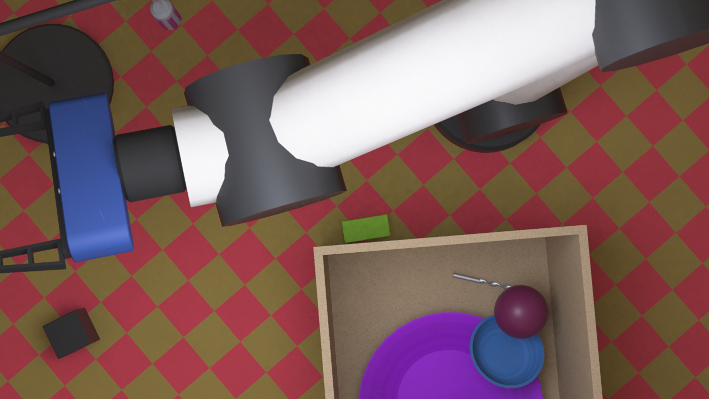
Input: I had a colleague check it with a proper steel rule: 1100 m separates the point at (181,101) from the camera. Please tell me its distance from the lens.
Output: It looks closer to 1118 mm, so I'd double-check that 1100 m.
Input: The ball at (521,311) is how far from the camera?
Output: Around 1017 mm.
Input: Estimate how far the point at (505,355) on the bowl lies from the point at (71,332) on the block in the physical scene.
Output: roughly 468 mm
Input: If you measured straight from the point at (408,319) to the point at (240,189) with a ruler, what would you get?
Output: My estimate is 390 mm.
